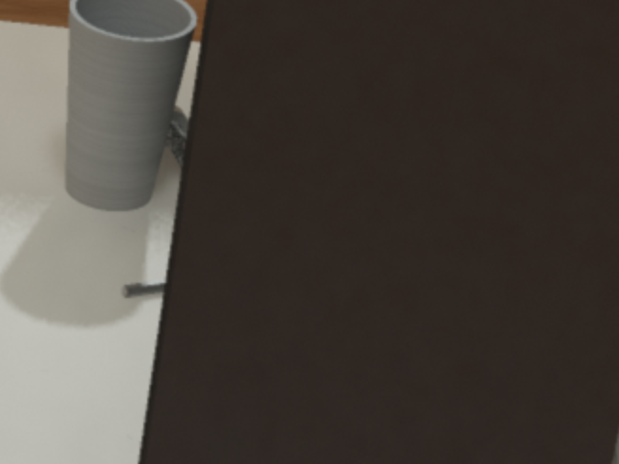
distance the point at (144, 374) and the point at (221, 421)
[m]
Approximately 0.31 m.
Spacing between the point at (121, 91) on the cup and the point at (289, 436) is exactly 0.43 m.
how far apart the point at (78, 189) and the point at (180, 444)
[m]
It comes to 0.44 m.
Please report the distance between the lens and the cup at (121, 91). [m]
1.99 m.
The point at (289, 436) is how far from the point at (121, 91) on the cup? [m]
The stated value is 0.43 m.
